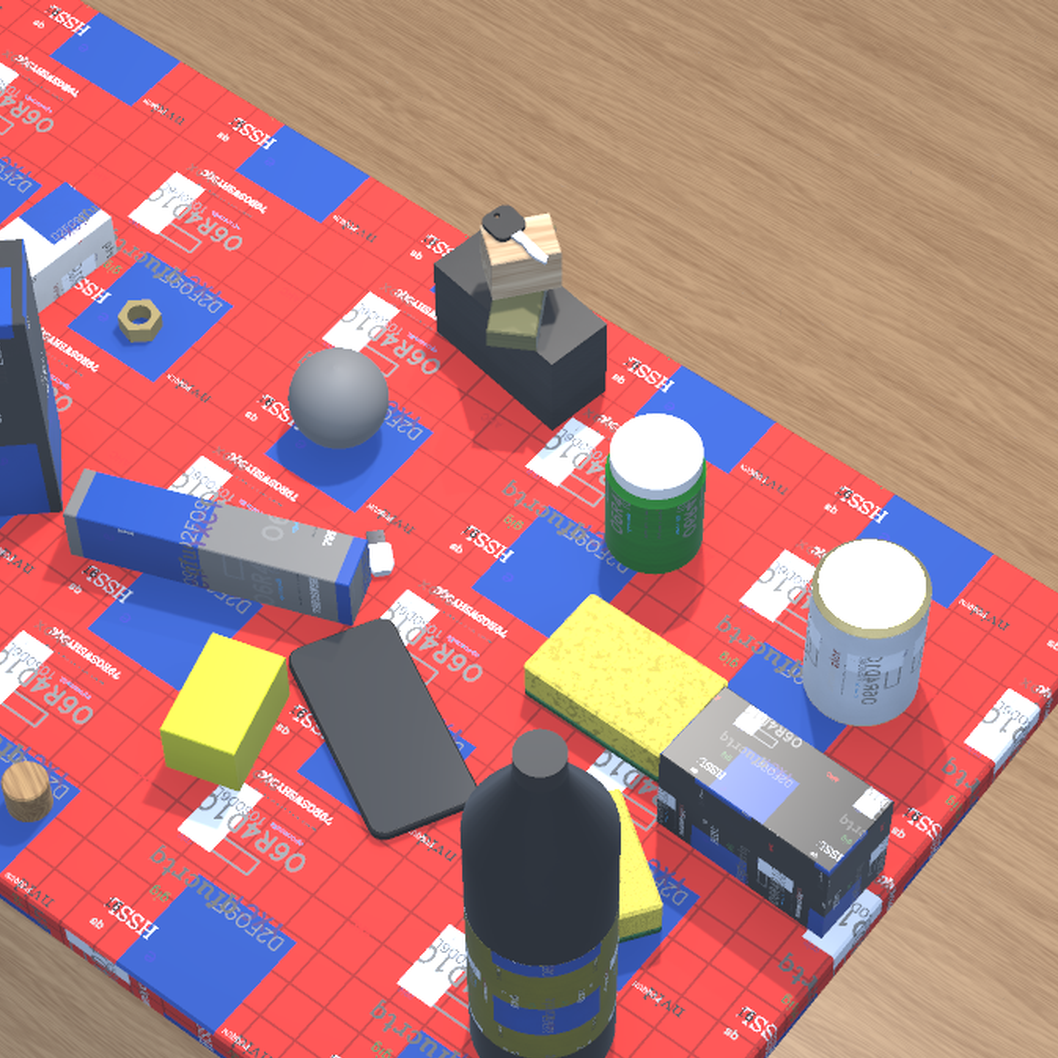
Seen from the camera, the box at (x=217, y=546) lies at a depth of 227 centimeters.
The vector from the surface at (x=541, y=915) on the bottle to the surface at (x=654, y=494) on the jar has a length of 39 centimeters.
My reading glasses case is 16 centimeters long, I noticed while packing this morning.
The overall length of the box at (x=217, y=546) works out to 20 centimeters.
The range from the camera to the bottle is 194 centimeters.
